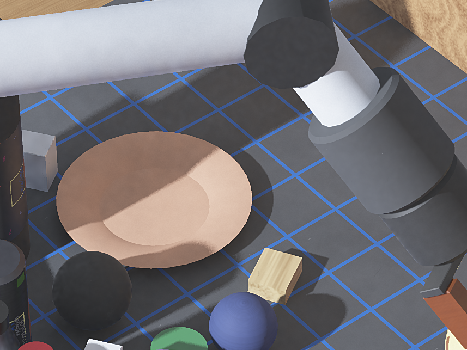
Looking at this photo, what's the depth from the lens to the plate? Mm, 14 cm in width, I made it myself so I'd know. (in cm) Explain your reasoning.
True size ~ 14.0 cm (as stated)
Opposite edges: (56, 199), (252, 199)
Size in pixels = 252 - 56 = 196 px
Focal length ~ 2440 px
Depth = focal length * true size / size in pixels = 2440 * 14.0 / 196 = 174.3 cm
